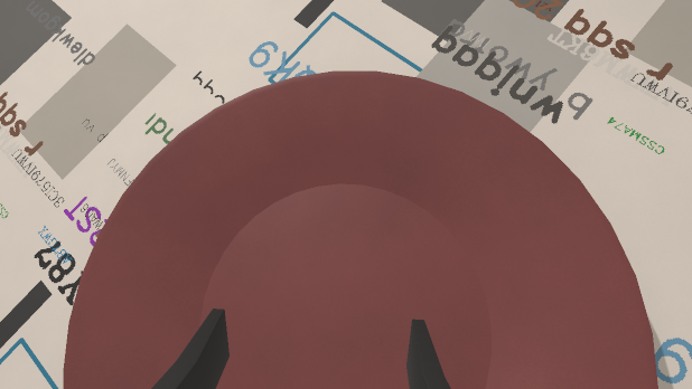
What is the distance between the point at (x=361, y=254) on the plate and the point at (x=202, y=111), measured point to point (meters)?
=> Approx. 0.11m.
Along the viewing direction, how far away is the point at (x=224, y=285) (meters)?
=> Approx. 0.16m.
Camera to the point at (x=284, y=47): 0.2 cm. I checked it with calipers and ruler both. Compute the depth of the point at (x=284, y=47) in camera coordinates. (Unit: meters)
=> That 0.2 cm doesn't fit this picture. I'd estimate 0.2m.
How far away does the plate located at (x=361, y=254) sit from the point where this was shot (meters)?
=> Approx. 0.16m.
